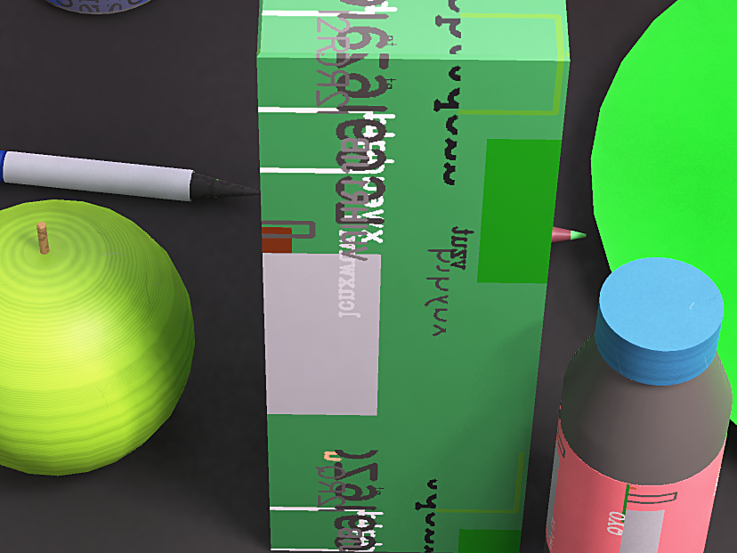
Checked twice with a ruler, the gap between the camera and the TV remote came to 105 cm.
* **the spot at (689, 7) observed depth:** 79 cm
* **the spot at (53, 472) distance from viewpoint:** 66 cm
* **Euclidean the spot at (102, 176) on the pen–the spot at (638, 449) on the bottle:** 23 cm
